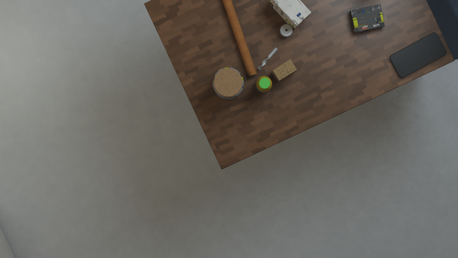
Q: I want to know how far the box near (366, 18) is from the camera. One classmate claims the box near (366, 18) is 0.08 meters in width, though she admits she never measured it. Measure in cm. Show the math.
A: Physical size: about 9.2 cm
Endpoints: (351, 22), (382, 15)
Apparent size = sqrt((382 - 351)^2 + (22 - 15)^2) = 32 px
Focal length: about 630 px
Depth = focal length * physical size / apparent size = 630 * 9.2 / 32 = 181.1 cm
